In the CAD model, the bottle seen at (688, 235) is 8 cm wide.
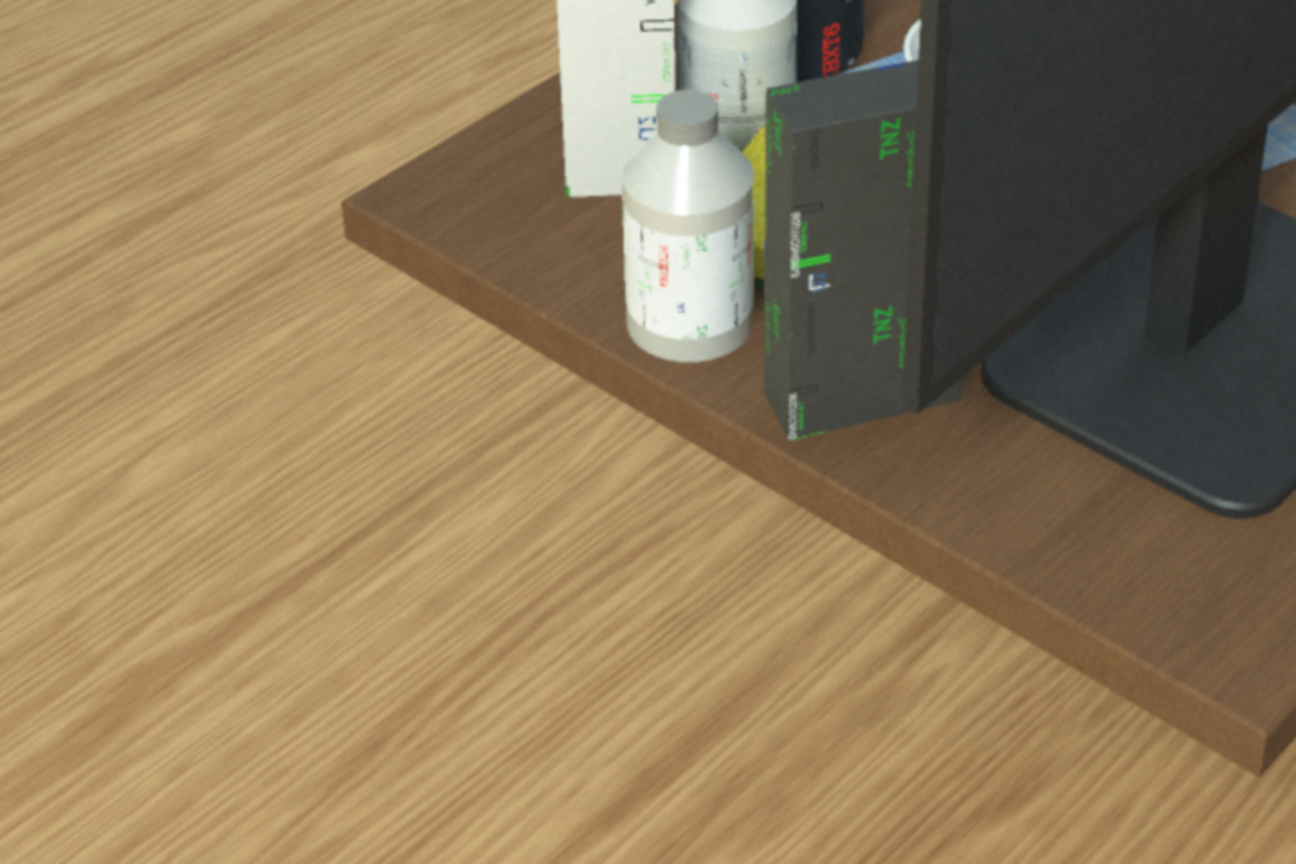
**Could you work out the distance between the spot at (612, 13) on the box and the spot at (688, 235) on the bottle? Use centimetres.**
19 cm

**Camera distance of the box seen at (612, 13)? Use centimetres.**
172 cm.

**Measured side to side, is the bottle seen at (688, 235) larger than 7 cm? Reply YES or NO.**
YES

